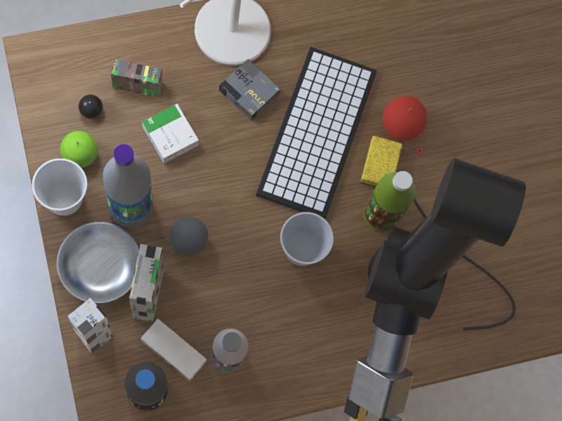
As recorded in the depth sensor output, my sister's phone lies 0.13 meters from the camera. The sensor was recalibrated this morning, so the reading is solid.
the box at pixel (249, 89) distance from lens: 2.12 meters
